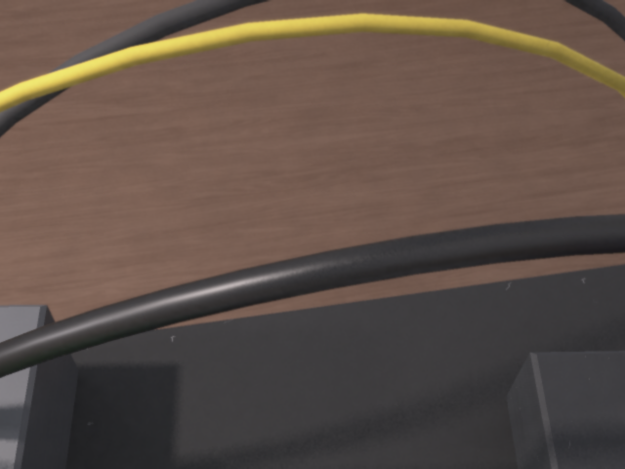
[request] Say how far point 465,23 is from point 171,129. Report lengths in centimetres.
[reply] 125.1
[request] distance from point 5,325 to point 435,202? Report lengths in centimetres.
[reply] 103
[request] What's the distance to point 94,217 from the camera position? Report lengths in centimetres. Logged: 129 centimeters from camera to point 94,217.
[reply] 129
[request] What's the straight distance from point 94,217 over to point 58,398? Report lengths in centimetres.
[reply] 95.4
